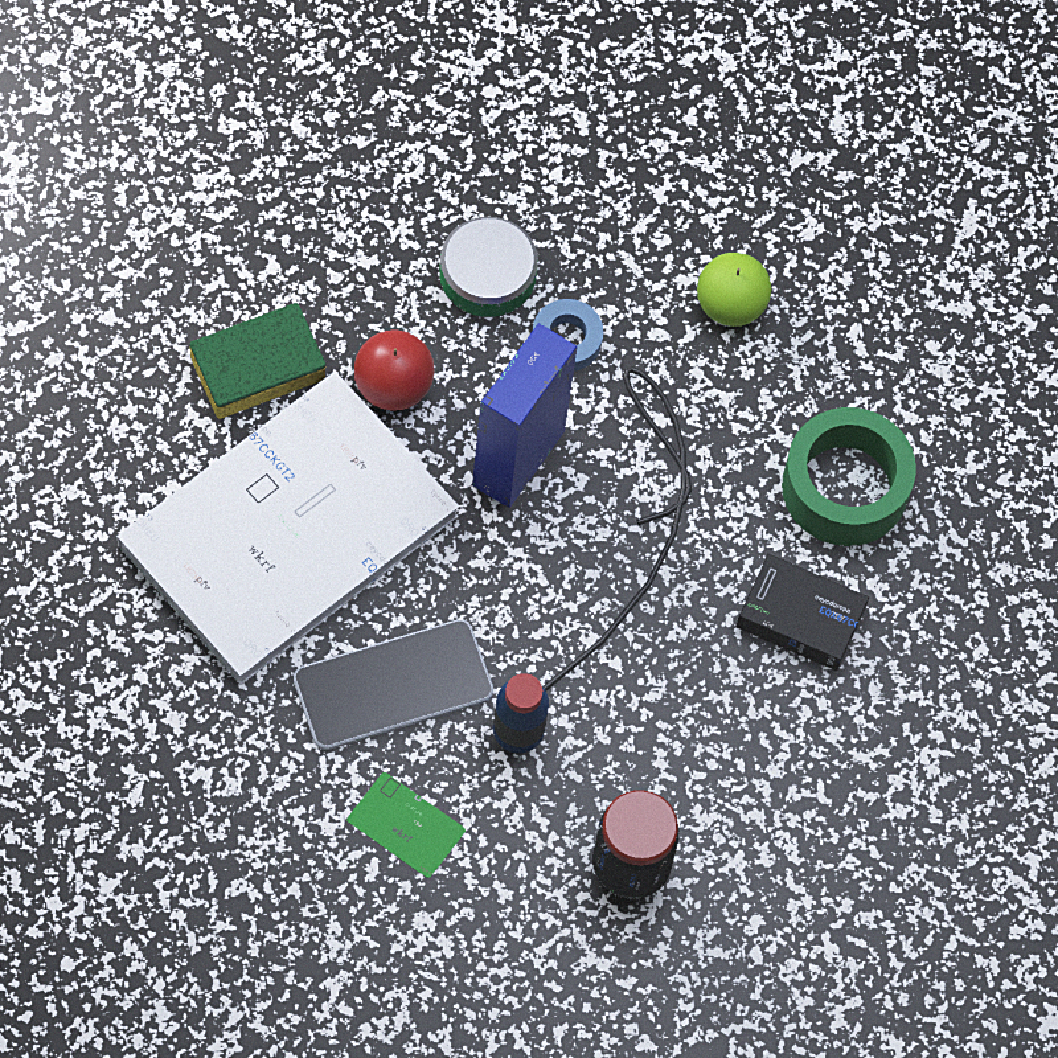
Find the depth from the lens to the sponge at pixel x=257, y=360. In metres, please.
3.65 metres
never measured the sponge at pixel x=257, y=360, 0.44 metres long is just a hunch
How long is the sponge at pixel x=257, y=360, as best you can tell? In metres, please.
0.1 metres
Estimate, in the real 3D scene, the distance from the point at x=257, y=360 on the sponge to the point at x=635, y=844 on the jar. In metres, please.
0.56 metres
